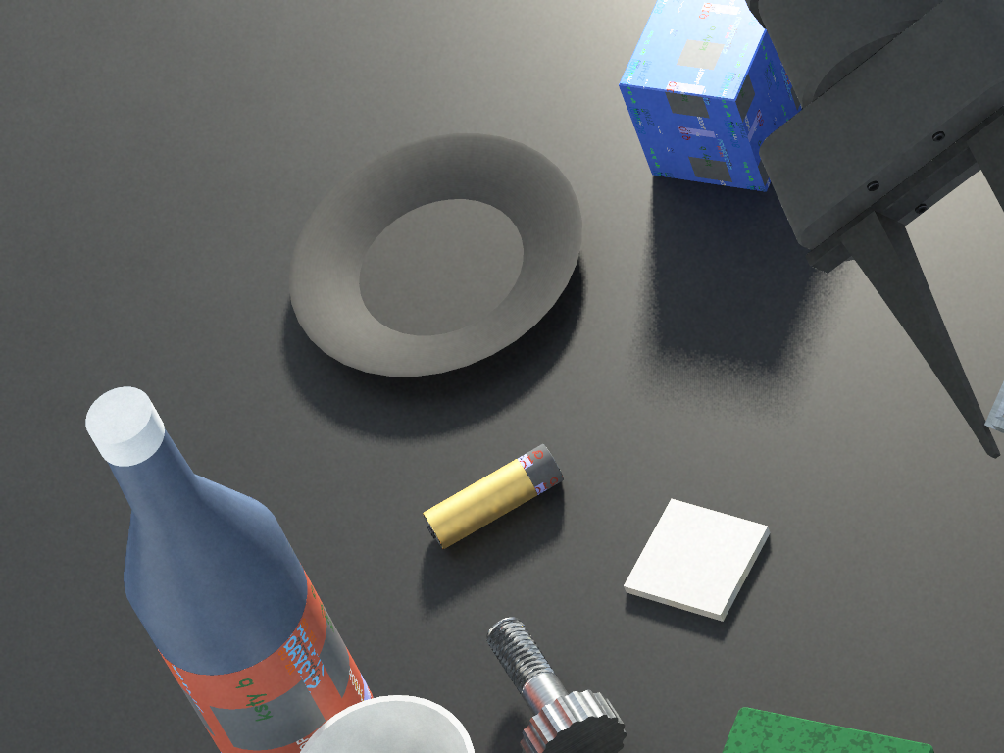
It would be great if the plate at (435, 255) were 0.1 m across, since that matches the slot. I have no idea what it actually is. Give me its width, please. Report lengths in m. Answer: 0.16
